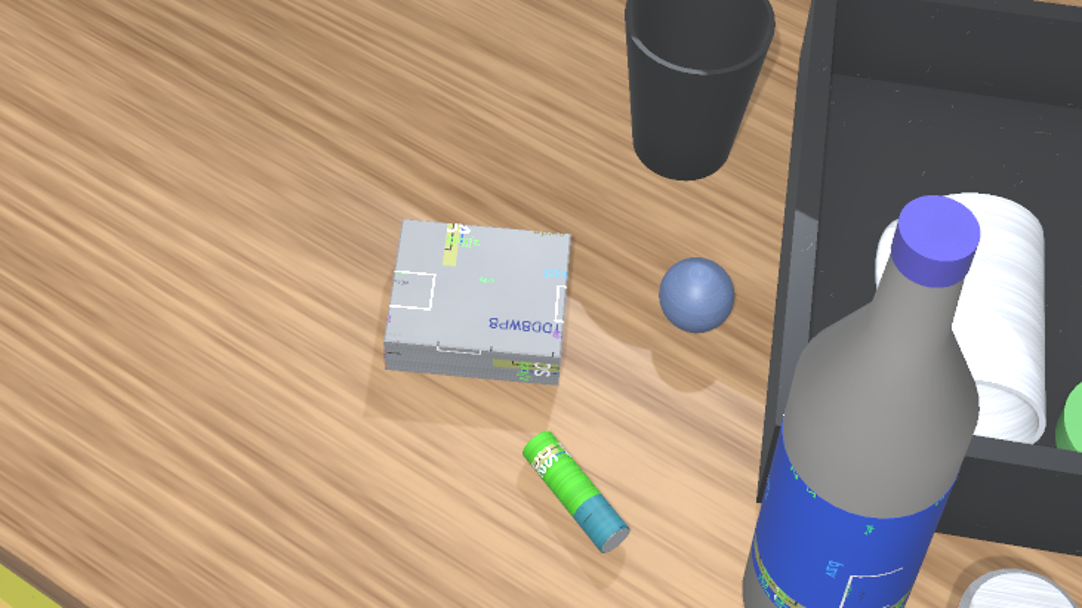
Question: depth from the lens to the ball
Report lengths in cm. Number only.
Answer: 102.5

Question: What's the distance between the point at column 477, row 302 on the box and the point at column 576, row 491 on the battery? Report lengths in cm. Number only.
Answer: 11.5

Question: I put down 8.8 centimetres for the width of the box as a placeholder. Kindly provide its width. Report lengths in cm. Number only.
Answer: 9.1

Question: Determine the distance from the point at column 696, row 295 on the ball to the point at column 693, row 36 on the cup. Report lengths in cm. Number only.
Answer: 16.3

